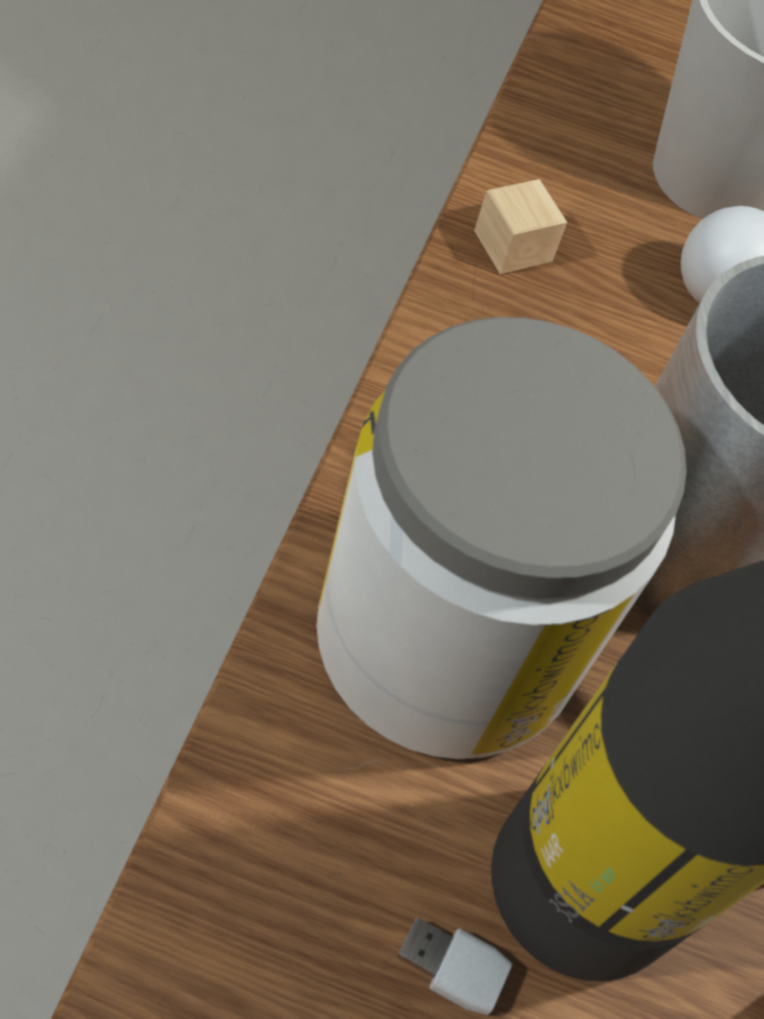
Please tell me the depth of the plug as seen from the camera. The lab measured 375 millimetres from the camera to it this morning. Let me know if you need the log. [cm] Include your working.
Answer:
Depth ≈ 37.5 cm (from the question)
No estimate is needed, so the answer is 37.5 cm.
